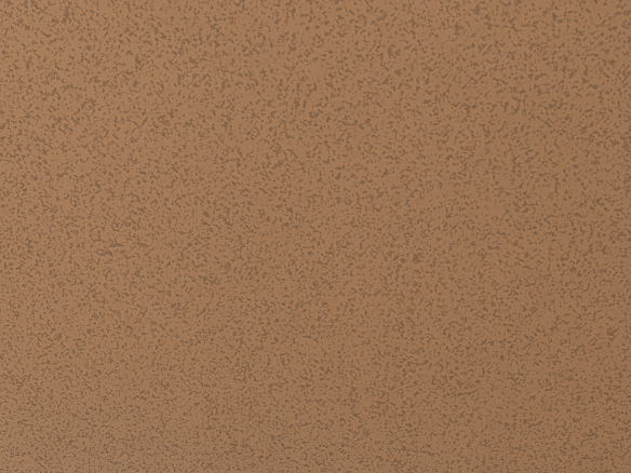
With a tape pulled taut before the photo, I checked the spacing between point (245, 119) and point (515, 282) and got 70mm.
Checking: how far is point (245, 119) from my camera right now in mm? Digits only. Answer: 170
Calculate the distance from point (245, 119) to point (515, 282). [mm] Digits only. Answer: 70
